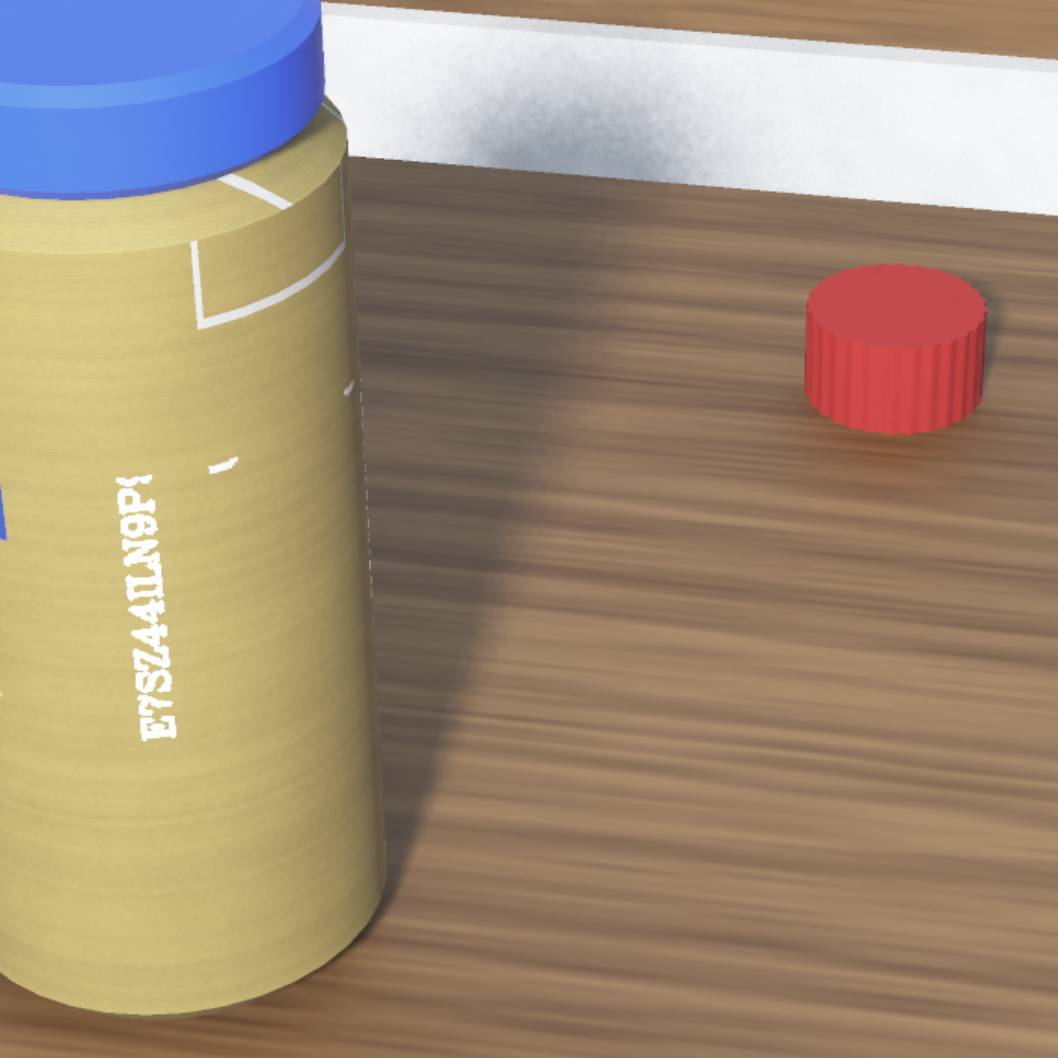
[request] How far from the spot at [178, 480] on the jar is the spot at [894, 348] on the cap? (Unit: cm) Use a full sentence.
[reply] As the crow flies, the spot at [894, 348] on the cap to the spot at [178, 480] on the jar is 20.9 cm.
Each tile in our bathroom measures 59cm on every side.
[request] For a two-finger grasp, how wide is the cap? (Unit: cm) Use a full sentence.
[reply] The width of the cap is 3.3 cm.
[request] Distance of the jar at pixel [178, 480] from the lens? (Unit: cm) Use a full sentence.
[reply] The camera is separated from the jar at pixel [178, 480] by 42.1 cm.
